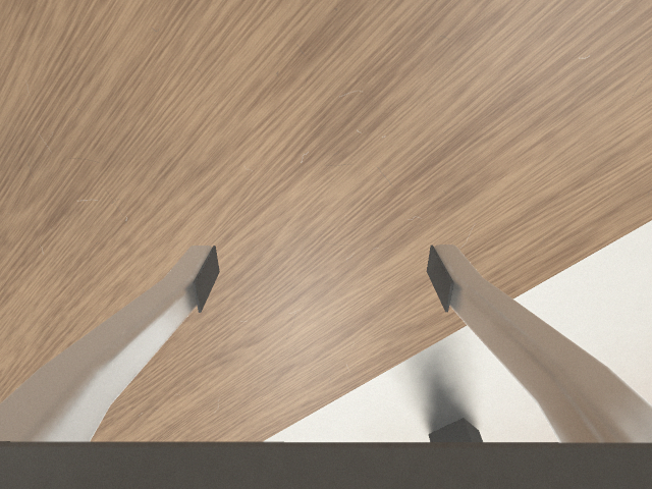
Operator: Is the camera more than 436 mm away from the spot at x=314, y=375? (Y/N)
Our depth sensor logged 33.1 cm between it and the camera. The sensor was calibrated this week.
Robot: N.
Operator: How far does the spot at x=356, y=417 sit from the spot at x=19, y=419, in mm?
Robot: 1637 mm.
